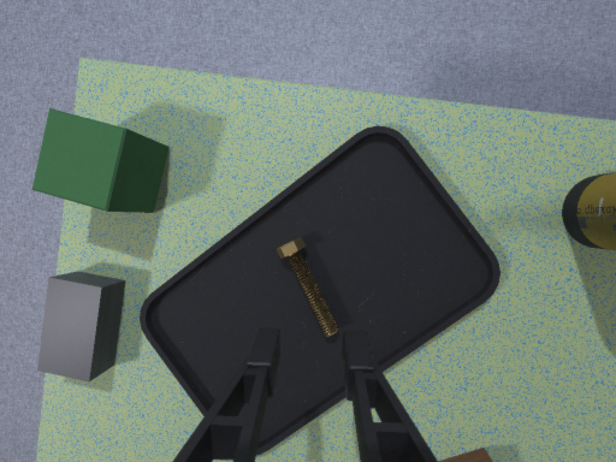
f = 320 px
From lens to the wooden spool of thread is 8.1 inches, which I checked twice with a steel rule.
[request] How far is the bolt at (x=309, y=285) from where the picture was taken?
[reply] 9.4 inches
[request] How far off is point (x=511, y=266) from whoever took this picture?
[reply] 9.5 inches
